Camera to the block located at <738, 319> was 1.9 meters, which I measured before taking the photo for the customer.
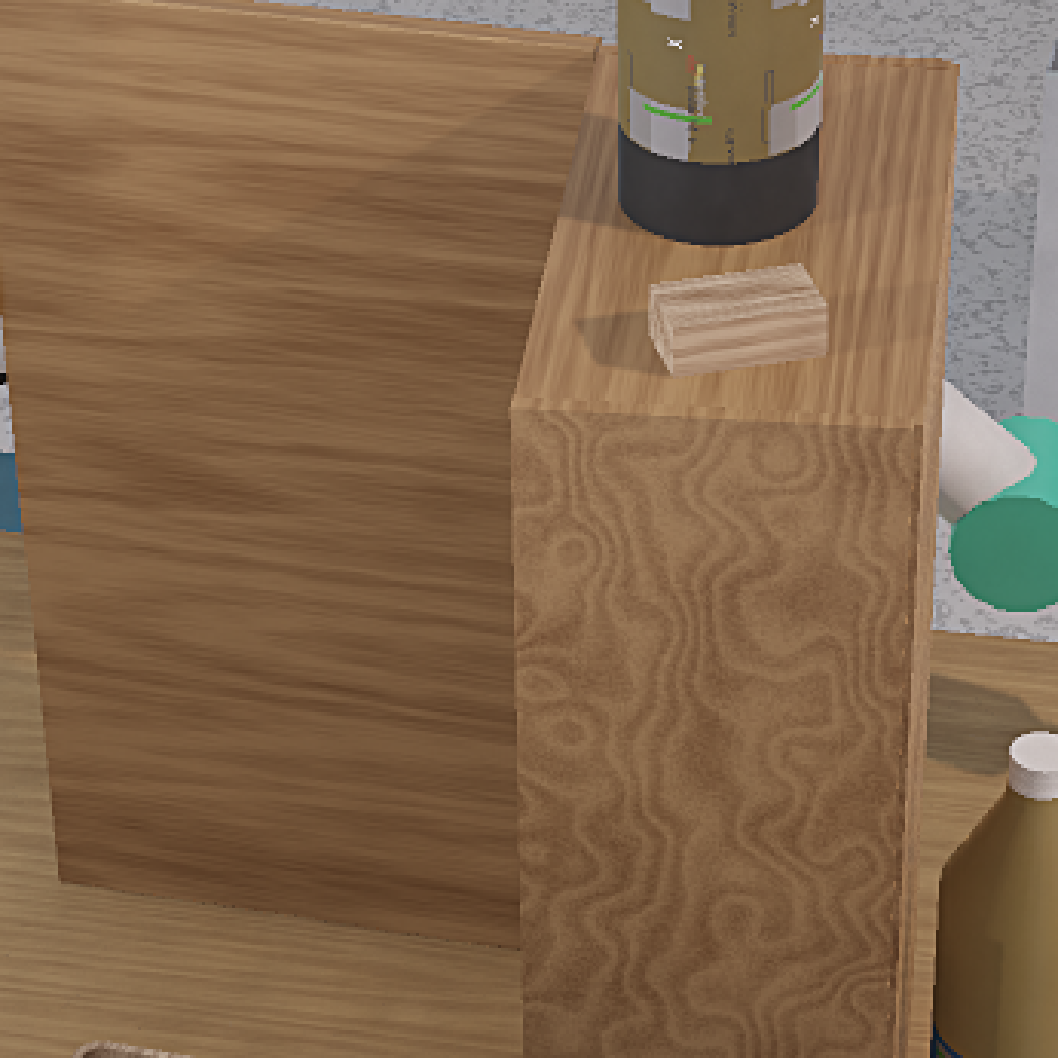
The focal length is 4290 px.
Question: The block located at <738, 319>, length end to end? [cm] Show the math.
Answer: Depth ≈ 190.0 cm (given)
Edge pixels: (649, 333), (828, 307)
Apparent span = √((828 - 649)² + (333 - 307)²) = 181 px
Real span = depth · apparent span / focal length = 190.0 · 181 / 4290 = 8.0 cm
